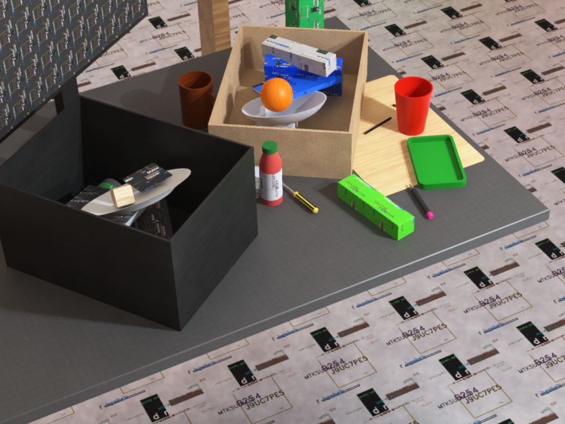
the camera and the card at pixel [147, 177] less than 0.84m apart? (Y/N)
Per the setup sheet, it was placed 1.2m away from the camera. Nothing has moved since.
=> N
